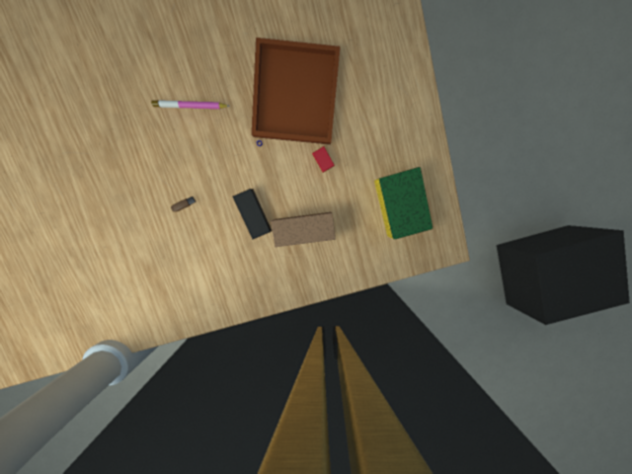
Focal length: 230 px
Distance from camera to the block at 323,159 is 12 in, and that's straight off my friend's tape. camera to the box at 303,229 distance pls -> Approx. 11.6 in
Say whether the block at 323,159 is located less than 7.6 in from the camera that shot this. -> No
